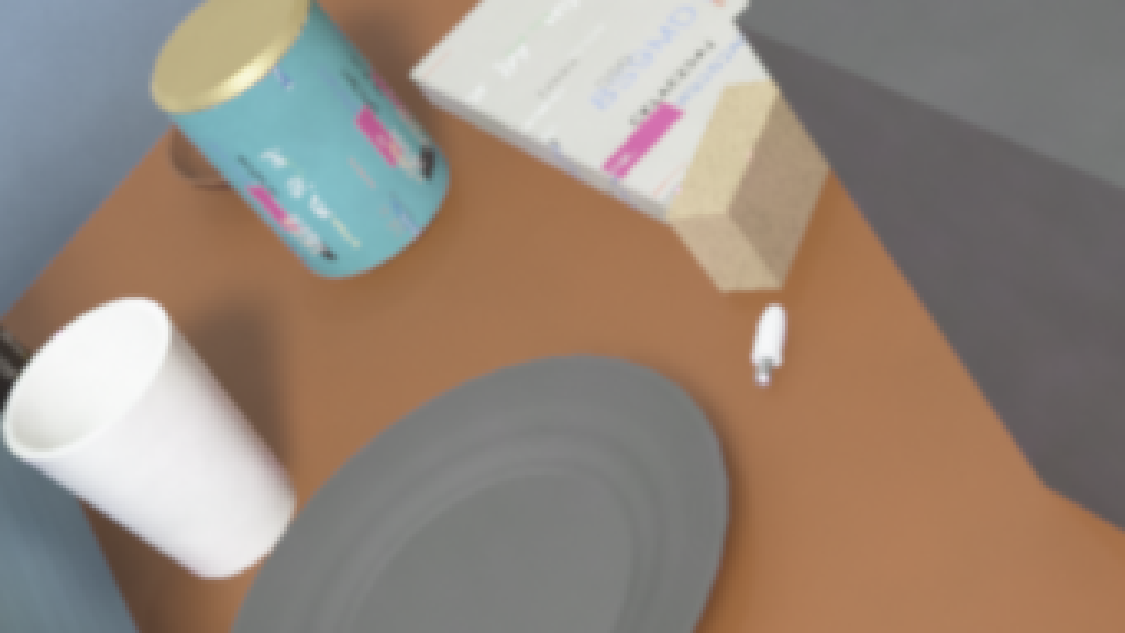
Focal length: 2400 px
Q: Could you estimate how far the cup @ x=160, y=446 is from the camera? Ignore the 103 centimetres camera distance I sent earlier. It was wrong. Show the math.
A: Real span ≈ 5.9 cm
Endpoints: (99, 506), (218, 388)
Apparent span = √((218 - 99)² + (506 - 388)²) = 168 px
Distance from the camera = focal length × real span / apparent span = 2400 × 5.9 / 168 = 84.3 cm
